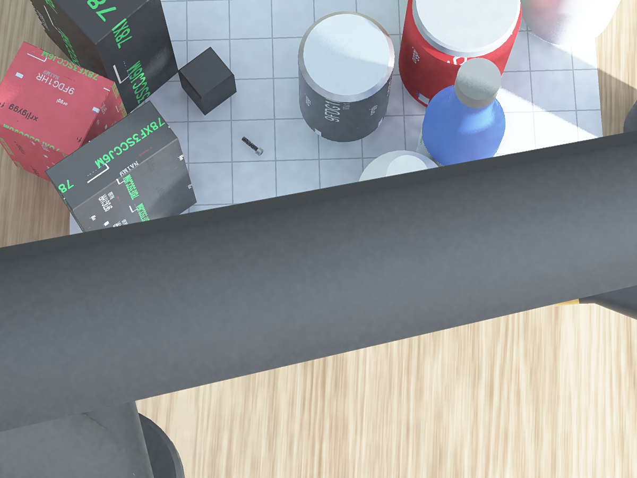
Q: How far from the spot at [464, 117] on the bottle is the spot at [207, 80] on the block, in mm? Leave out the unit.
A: 255
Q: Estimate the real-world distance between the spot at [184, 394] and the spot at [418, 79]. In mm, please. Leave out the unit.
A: 313
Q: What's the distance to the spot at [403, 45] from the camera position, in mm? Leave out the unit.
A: 1161
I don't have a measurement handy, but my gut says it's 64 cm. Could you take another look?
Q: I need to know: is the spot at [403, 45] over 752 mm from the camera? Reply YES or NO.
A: YES.
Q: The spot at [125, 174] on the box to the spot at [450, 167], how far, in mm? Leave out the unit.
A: 450
